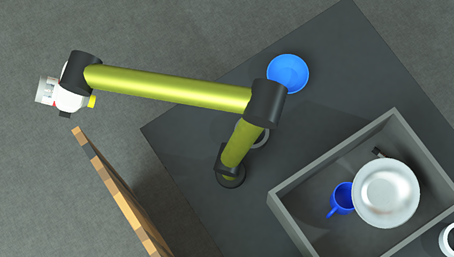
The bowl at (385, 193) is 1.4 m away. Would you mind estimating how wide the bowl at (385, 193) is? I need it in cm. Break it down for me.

Distance from the camera = 140.0 cm (your figure)
Edges: (351, 193), (419, 193)
Span in pixels = 419 − 351 = 68 px
Focal length ≈ 720 px
Real span = distance from the camera × span in pixels ÷ focal length = 140.0 × 68 ÷ 720 = 13.2 cm
